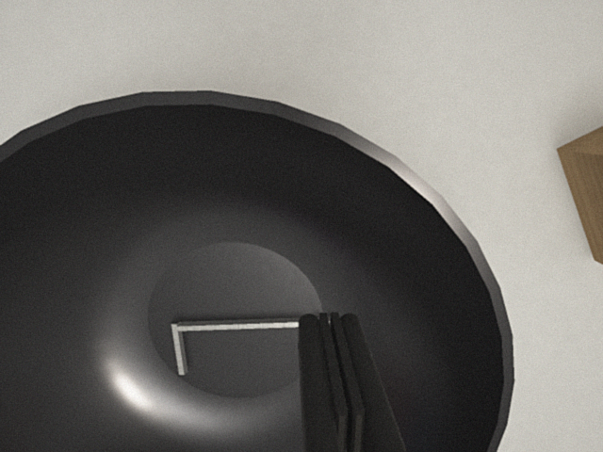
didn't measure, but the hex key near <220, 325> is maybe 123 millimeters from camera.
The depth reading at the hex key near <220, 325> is 150 millimeters.
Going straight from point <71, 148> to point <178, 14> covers 59 millimeters.
